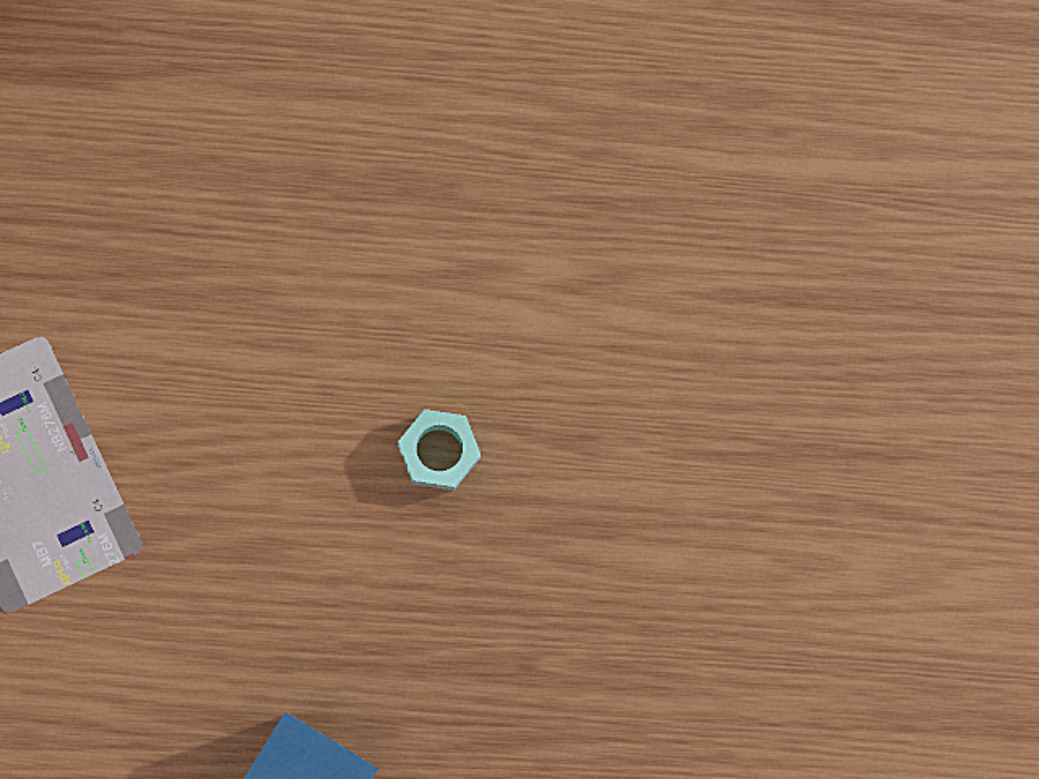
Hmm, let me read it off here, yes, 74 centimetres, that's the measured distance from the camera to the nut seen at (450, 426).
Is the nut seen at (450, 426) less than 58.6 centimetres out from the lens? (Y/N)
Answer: N
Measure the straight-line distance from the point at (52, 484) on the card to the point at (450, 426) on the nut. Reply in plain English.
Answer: Taking depth into account, the point at (52, 484) on the card and the point at (450, 426) on the nut are 12.1 centimetres apart.
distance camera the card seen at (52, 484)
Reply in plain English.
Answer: The z-distance from the camera to the card seen at (52, 484) is 74.2 centimetres.
